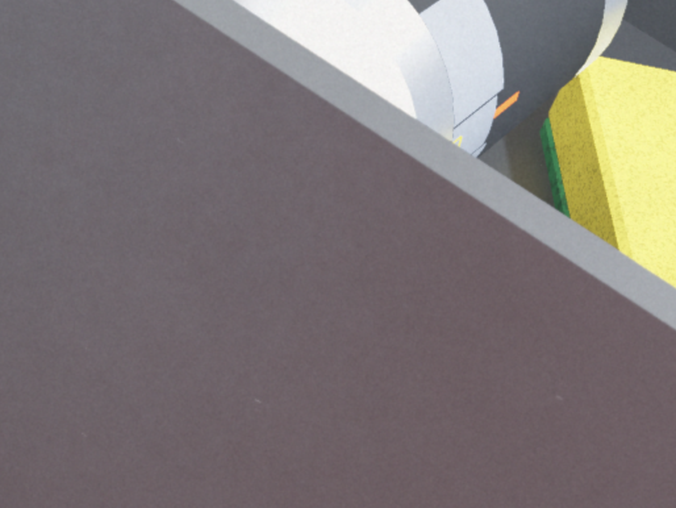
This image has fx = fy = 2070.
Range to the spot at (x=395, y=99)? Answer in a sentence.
The distance from the camera to the spot at (x=395, y=99) is 420 mm.
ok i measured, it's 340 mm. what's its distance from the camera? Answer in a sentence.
The distance from the camera to the spot at (x=395, y=99) is 340 mm.
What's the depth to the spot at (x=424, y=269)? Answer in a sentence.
The depth of the spot at (x=424, y=269) is 182 mm.
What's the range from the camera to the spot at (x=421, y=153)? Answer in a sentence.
The z-distance from the camera to the spot at (x=421, y=153) is 178 mm.
